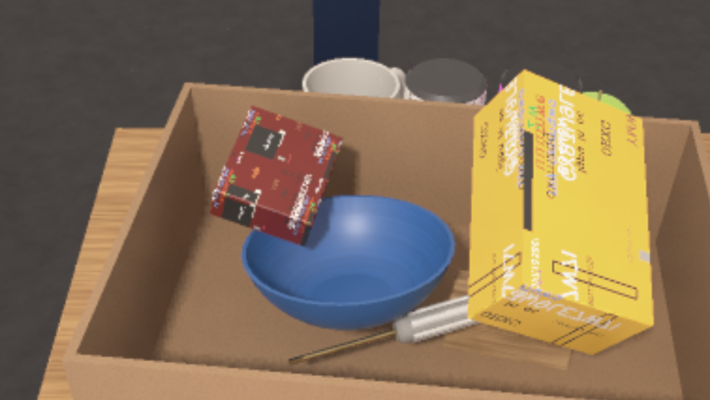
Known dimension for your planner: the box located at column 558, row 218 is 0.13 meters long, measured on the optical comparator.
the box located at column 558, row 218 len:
0.13 meters
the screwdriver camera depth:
0.517 meters
